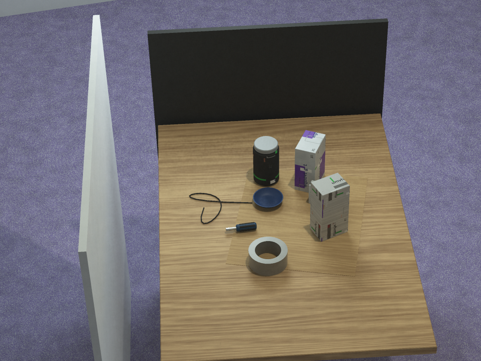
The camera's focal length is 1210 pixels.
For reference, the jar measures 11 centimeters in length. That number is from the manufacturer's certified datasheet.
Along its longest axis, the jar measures 11 centimeters.
